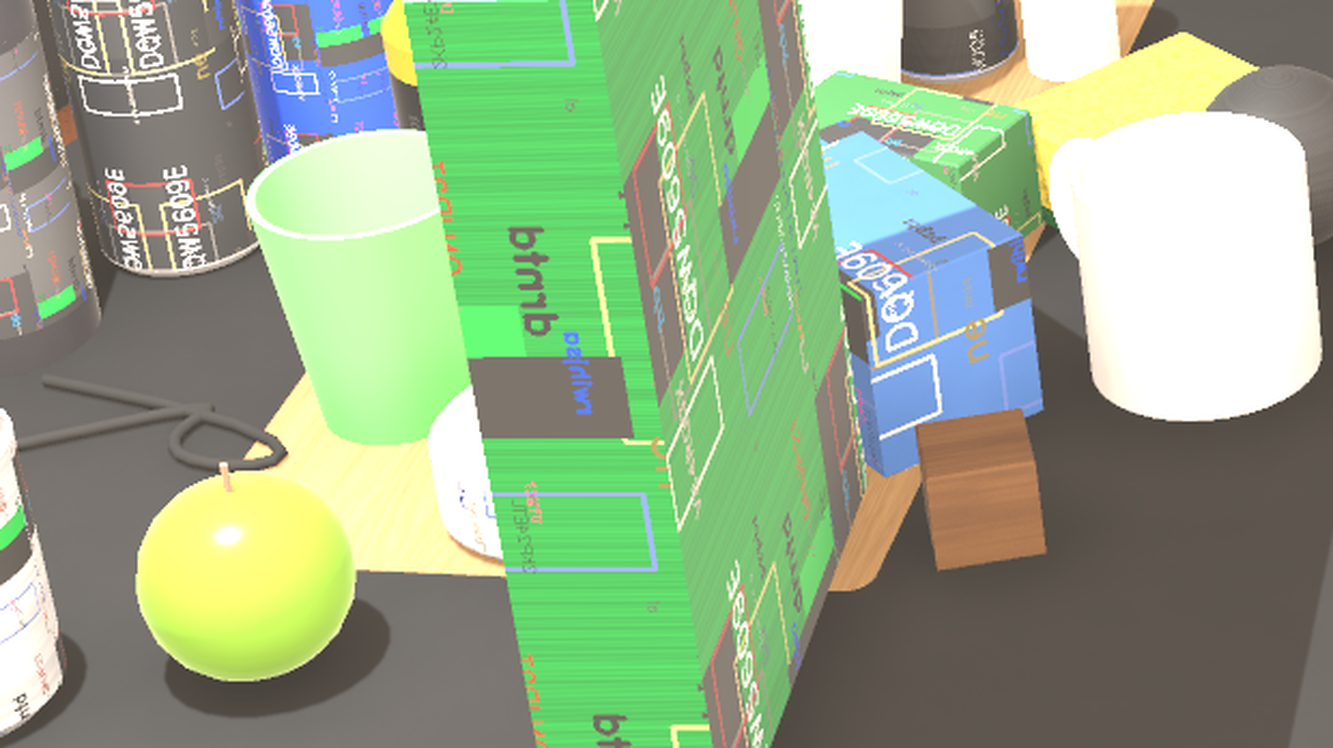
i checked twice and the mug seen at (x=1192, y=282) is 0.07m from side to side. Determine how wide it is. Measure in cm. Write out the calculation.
Physical span ≈ 7.0 cm (given)
No estimate is needed, so the answer is 7.0 cm.
